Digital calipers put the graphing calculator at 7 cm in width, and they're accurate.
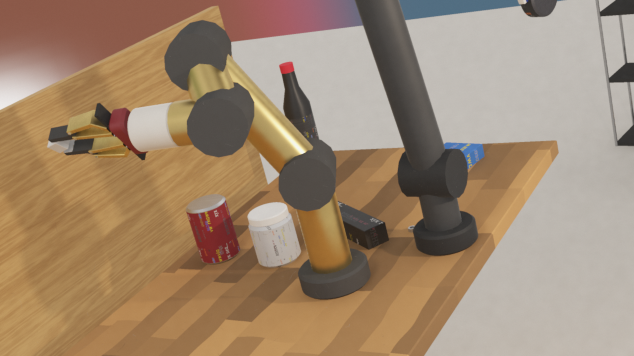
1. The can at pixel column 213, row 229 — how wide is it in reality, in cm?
The can at pixel column 213, row 229: about 7 cm.
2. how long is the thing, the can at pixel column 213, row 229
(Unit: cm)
I'd put the can at pixel column 213, row 229 at 12 cm.
